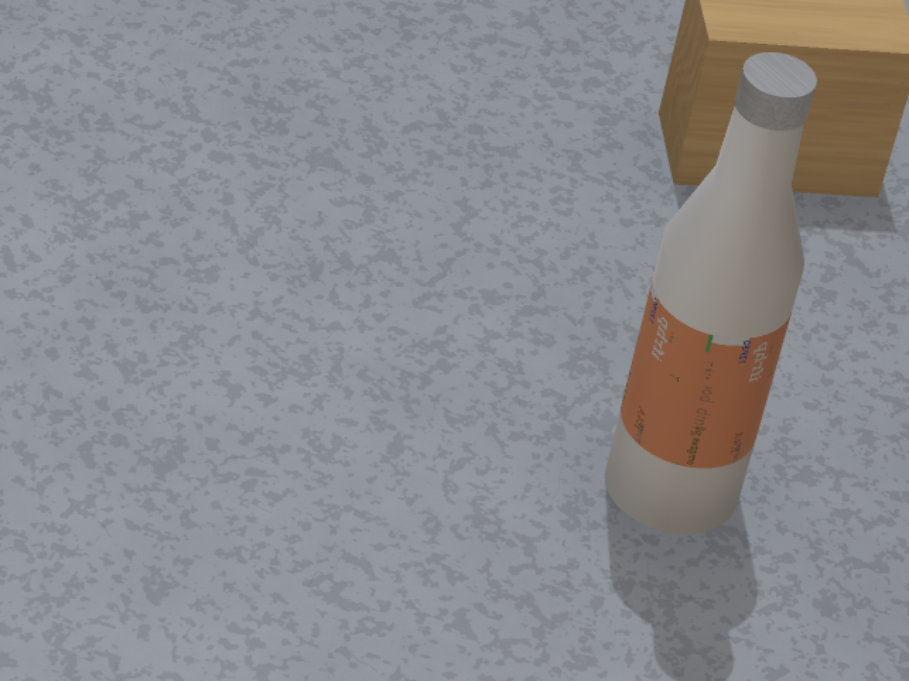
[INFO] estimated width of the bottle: 0.06 m
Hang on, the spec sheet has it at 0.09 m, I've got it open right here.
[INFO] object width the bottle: 0.09 m
